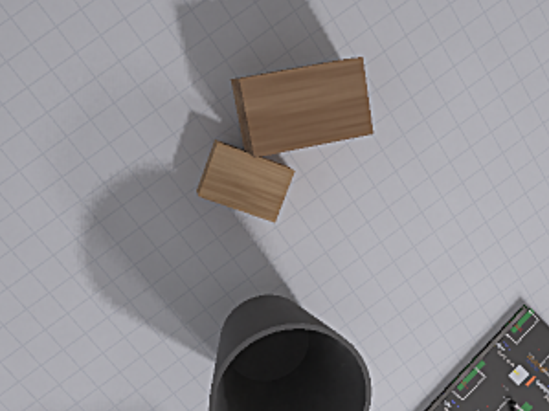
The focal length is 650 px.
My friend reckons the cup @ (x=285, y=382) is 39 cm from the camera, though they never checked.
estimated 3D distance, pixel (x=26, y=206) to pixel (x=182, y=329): 12 cm
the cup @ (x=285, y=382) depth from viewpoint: 43 cm
